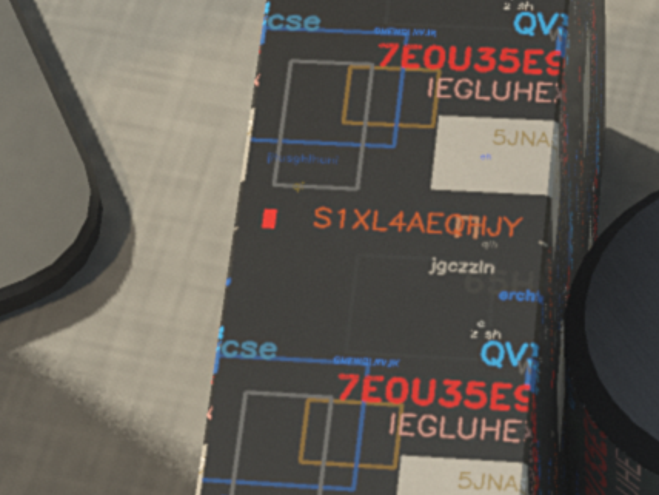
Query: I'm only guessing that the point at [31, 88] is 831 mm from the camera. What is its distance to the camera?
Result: Approximately 865 mm.
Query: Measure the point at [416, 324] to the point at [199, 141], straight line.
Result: Approximately 237 mm.
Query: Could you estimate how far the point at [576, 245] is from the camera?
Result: Approximately 750 mm.
